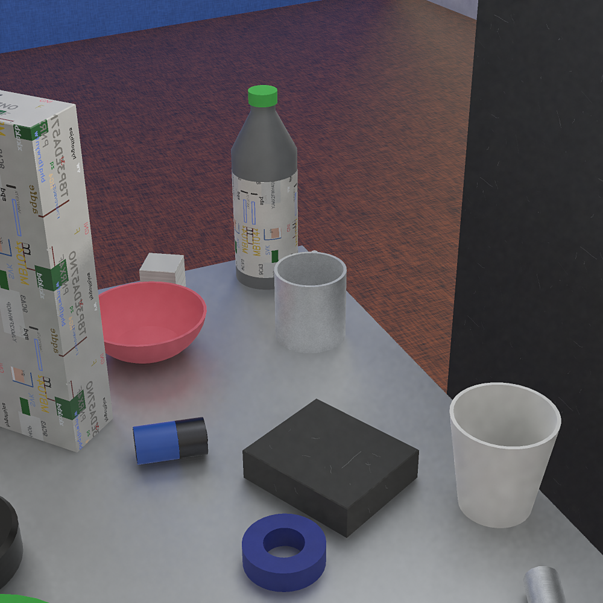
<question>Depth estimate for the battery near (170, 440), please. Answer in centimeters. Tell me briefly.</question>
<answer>90.5 centimeters.</answer>
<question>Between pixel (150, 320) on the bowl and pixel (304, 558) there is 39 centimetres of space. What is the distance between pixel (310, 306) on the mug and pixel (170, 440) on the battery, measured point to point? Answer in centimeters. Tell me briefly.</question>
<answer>21.3 centimeters</answer>
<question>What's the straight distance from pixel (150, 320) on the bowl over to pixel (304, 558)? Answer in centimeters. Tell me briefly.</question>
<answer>Straight line: 39 centimeters.</answer>
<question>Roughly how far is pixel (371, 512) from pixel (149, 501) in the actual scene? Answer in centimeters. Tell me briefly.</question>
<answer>Straight line: 18.4 centimeters.</answer>
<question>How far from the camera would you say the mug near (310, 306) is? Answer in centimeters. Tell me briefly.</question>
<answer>That's 104.6 centimeters.</answer>
